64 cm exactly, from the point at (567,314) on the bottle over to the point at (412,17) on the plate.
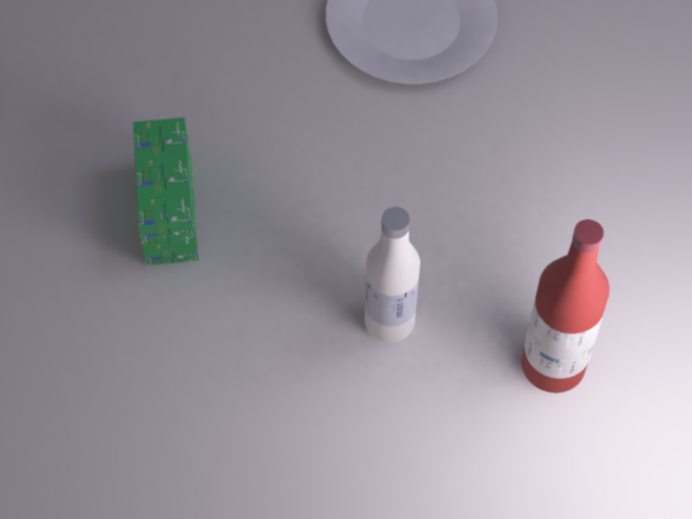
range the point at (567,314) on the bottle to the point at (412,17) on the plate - 64 cm
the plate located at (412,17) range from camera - 225 cm
